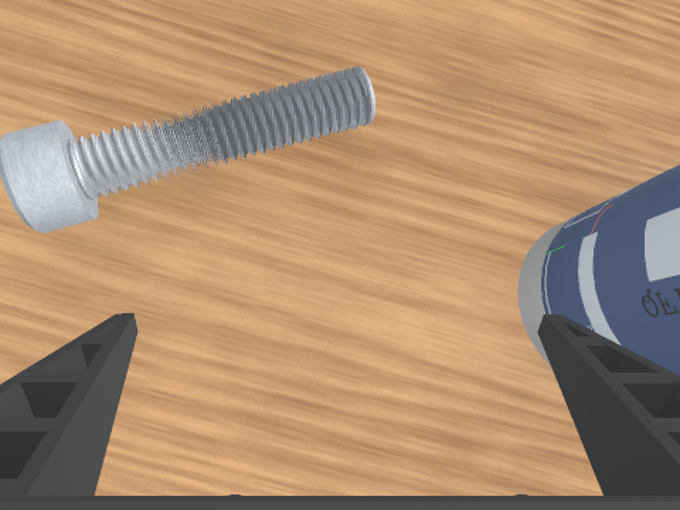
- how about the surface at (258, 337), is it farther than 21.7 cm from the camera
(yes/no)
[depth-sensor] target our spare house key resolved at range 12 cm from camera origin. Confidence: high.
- no
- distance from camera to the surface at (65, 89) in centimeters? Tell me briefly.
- The depth is 17.5 cm.
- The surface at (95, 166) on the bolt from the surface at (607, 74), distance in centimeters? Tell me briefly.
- roughly 19.3 cm
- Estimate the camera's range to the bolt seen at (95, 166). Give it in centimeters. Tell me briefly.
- Estimated at 14.9 cm.
